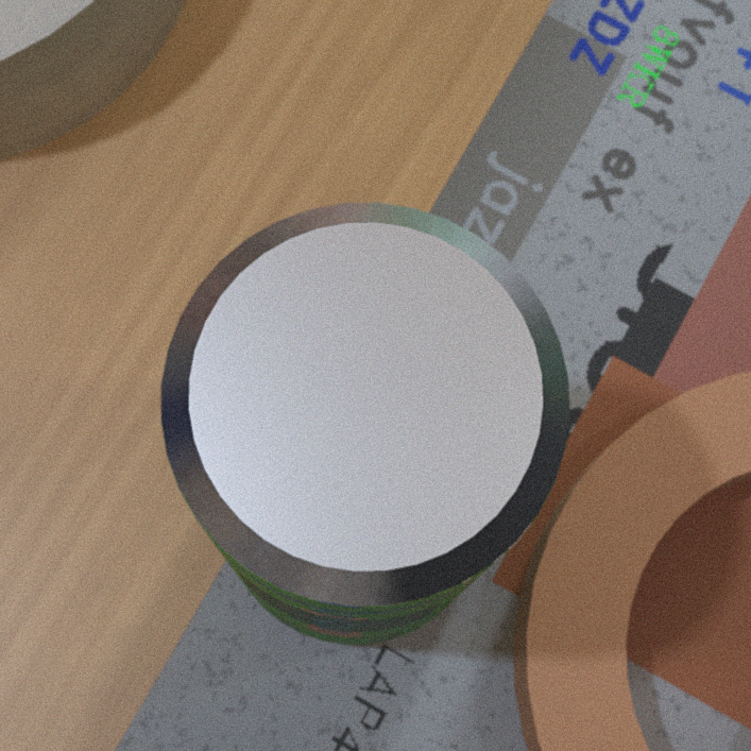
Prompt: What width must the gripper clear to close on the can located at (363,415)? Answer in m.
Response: 0.053 m

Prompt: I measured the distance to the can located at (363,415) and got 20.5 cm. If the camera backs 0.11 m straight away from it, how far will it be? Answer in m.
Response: 0.315 m

